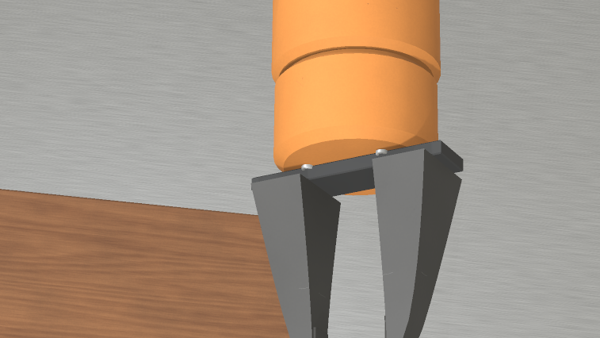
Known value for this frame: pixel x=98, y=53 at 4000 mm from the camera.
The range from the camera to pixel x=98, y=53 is 4000 mm.
